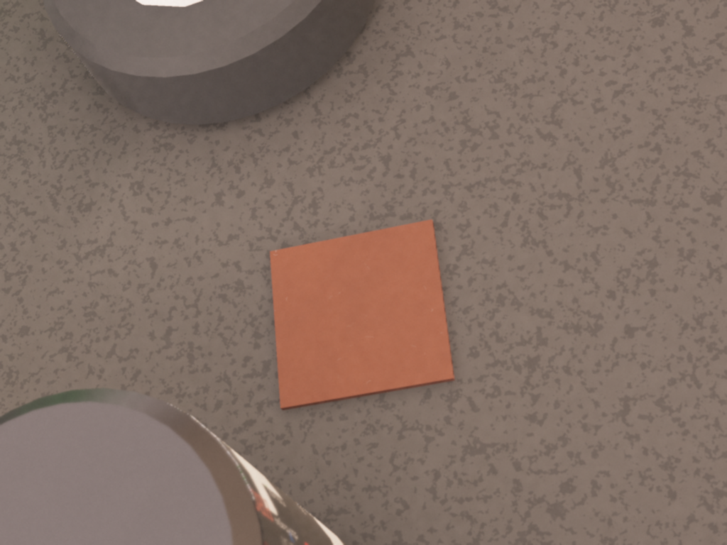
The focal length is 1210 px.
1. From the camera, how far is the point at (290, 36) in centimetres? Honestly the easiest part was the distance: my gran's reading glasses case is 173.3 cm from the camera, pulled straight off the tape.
About 35 centimeters from the camera.
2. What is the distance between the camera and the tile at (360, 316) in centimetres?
33.8 centimeters, roughly.
